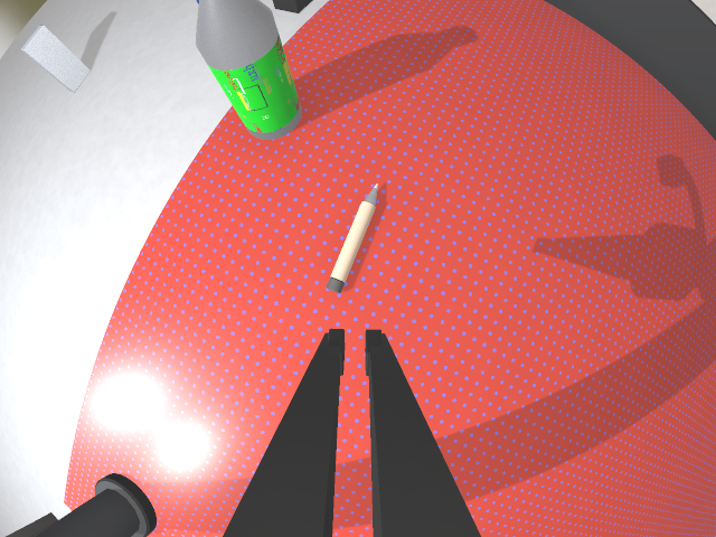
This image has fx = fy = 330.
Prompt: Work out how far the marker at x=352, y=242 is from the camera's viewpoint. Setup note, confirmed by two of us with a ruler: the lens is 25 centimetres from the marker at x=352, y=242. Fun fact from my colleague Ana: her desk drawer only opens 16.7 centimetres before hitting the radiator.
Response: 25 centimetres.

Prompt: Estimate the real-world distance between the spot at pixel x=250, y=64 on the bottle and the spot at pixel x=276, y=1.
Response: 128 centimetres.

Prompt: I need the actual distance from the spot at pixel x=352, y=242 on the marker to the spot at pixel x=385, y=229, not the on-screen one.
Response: 3.1 centimetres.

